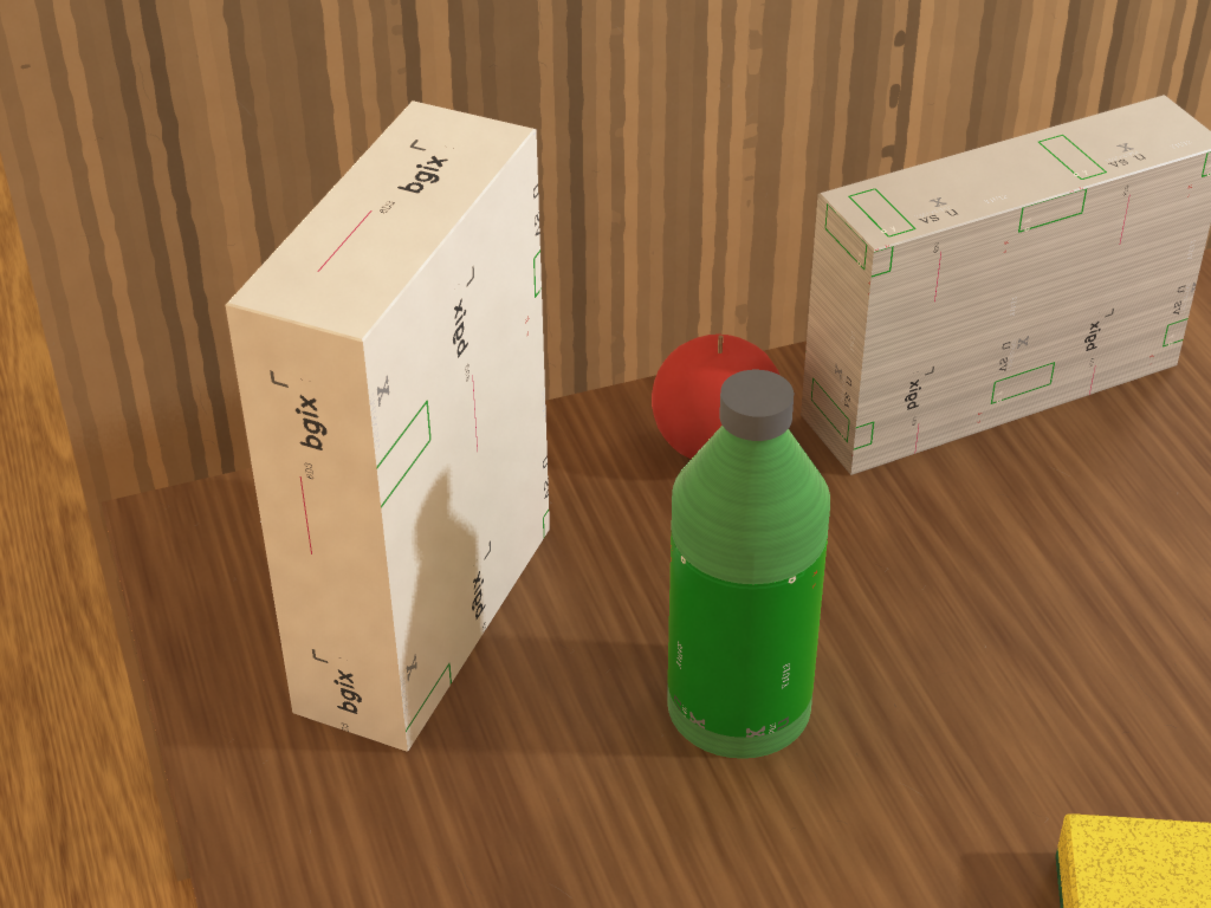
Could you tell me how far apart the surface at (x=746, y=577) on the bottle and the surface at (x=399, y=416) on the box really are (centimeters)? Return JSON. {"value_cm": 16.1}
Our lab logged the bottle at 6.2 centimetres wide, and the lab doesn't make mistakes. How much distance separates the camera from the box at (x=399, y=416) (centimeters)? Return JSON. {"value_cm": 77.9}
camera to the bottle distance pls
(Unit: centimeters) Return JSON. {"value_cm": 80.6}
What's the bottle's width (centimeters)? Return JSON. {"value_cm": 6.2}
